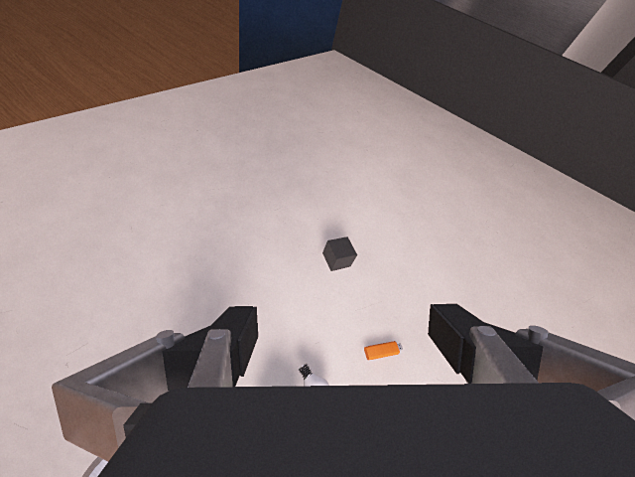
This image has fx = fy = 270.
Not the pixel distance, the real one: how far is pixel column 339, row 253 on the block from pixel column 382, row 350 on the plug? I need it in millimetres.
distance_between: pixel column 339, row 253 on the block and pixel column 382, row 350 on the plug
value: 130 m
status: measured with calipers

Roughly 127 mm. The 130 m figure must have the wrong number or unit.

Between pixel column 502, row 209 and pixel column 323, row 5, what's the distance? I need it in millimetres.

966 mm

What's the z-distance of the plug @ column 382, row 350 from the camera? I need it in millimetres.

321 mm

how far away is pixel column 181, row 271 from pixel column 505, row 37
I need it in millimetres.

873 mm

